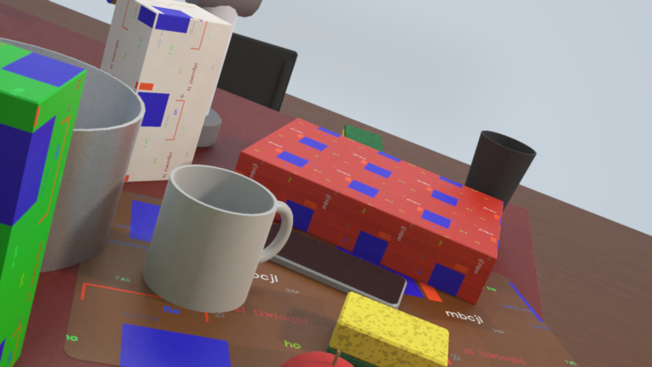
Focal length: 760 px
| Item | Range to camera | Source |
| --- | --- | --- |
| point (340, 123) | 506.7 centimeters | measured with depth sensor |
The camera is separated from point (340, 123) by 506.7 centimeters.
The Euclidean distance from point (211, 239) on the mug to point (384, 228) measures 24.9 centimeters.
